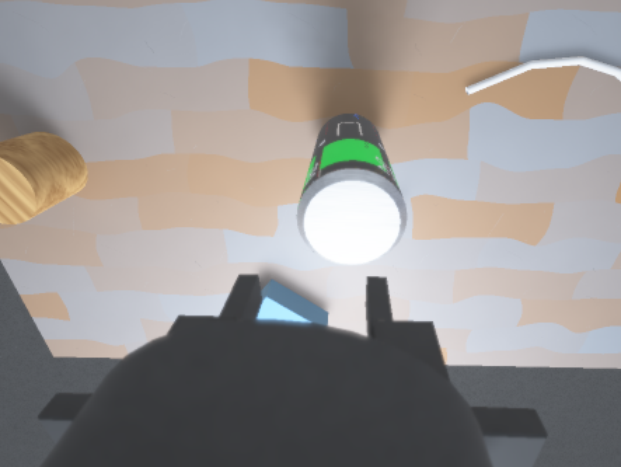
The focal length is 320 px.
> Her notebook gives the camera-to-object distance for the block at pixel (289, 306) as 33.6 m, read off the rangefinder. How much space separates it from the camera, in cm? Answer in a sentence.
It looks closer to 33.6 centimetres, so I'd double-check that 33.6 m.
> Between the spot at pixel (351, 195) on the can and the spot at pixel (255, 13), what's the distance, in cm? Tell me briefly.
Approximately 17 centimetres.
